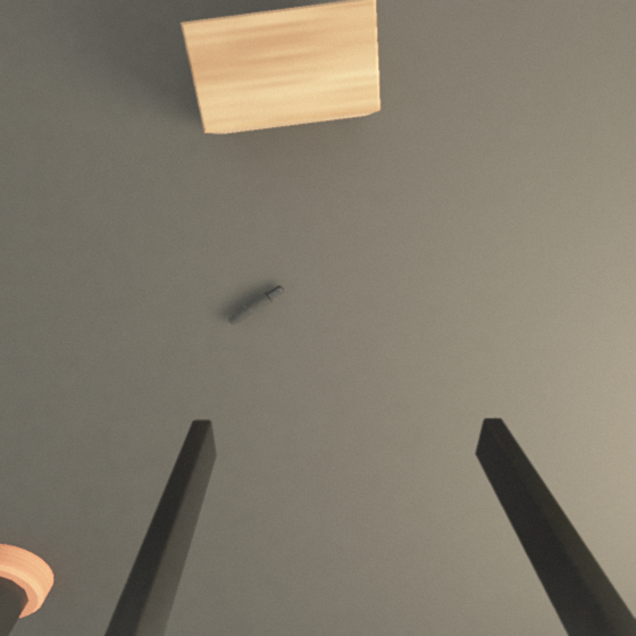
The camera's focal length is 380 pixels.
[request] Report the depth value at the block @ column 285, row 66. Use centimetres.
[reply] 16.8 centimeters
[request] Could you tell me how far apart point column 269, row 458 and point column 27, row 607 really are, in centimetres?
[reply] 29.4 centimeters
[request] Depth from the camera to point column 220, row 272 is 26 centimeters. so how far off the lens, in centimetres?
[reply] 26 centimeters
